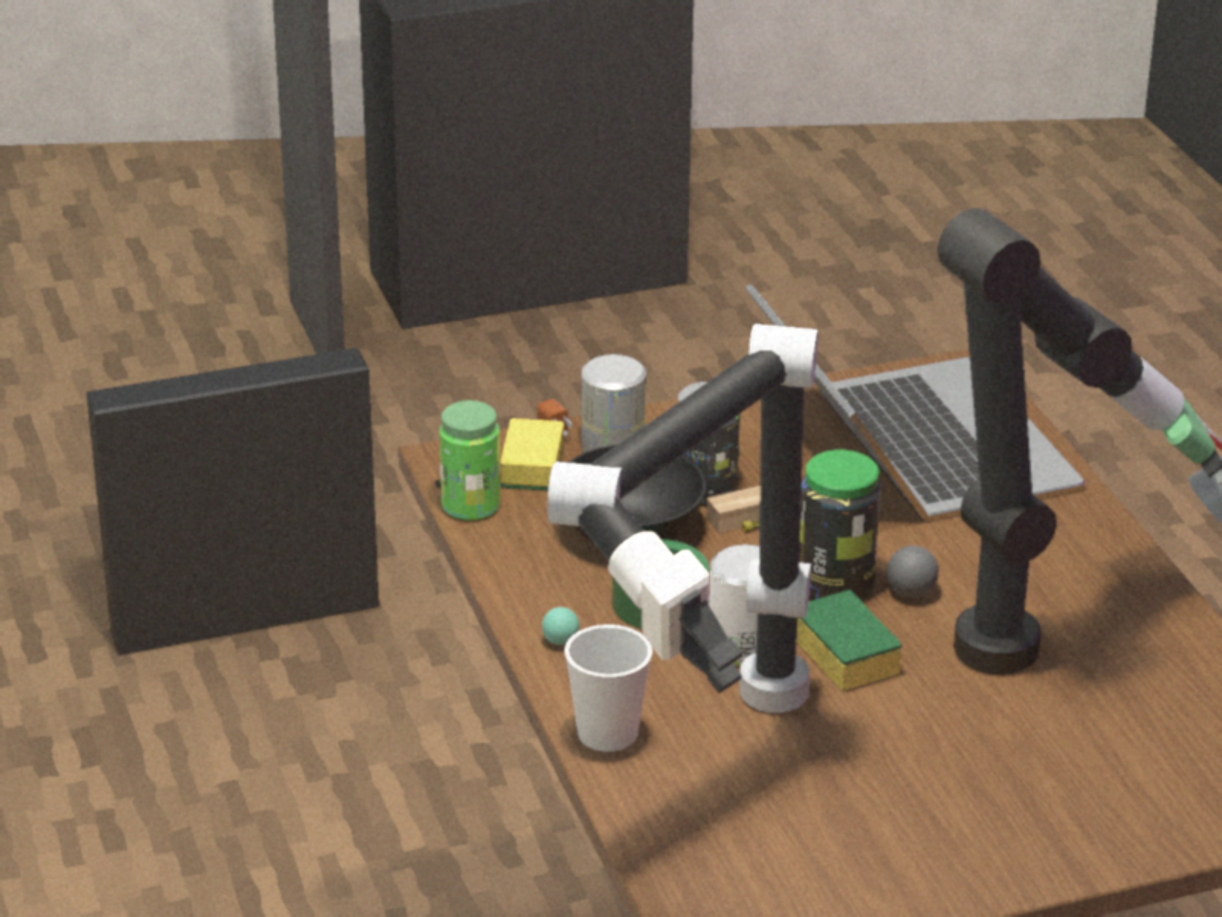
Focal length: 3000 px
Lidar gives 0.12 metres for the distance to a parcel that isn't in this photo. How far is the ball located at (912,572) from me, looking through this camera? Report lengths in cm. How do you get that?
Physical span ≈ 5.6 cm
Endpoints: (886, 571), (938, 571)
Span in pixels = 938 − 886 = 52 px
Distance = focal length × physical span / span in pixels = 3000 × 5.6 / 52 = 323.1 cm
